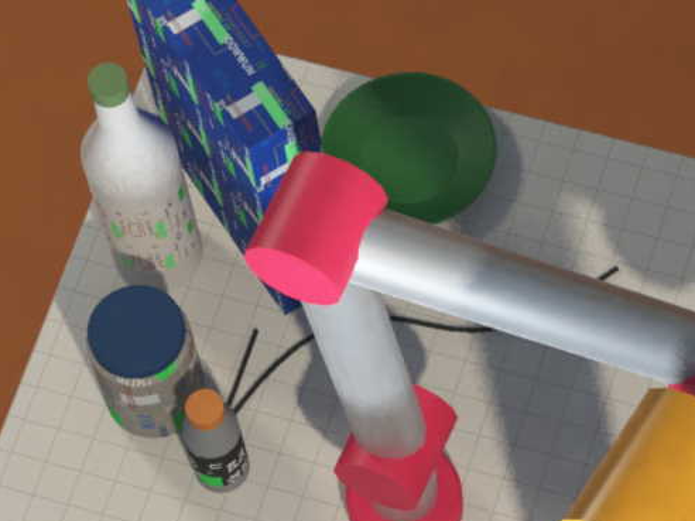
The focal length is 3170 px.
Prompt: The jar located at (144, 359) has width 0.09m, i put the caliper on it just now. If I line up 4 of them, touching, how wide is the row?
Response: 0.36m.

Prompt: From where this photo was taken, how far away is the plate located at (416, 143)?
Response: 2.98m.

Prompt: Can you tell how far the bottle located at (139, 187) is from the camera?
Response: 2.75m.

